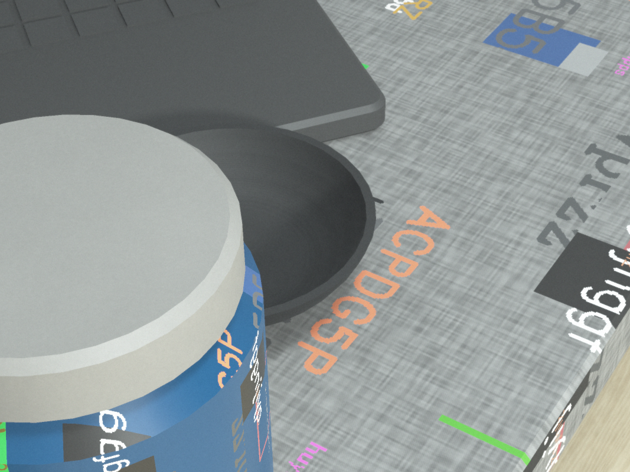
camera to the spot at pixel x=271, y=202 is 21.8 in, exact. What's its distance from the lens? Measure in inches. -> 21.8 in
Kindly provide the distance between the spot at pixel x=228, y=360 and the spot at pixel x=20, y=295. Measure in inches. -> 1.9 in
